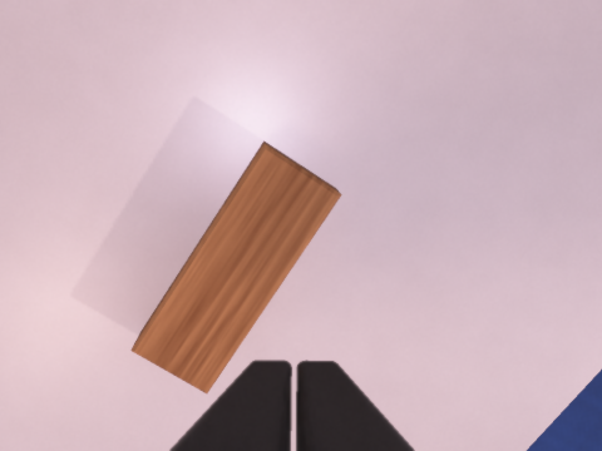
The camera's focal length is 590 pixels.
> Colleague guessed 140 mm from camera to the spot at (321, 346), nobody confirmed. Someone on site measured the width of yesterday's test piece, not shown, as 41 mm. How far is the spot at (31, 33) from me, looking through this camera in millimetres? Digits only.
142
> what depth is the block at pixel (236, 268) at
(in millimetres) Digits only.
142
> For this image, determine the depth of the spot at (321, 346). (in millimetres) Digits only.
163
